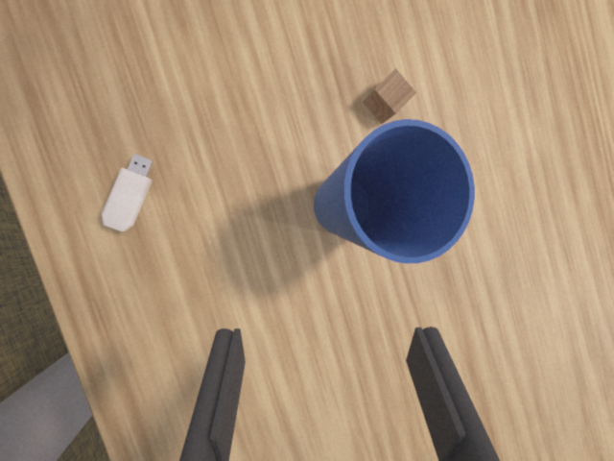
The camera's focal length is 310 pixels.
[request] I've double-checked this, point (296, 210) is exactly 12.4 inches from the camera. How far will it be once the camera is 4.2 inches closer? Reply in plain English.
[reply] That would be 8.2 inches.
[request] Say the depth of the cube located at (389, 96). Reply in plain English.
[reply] That's 11.8 inches.
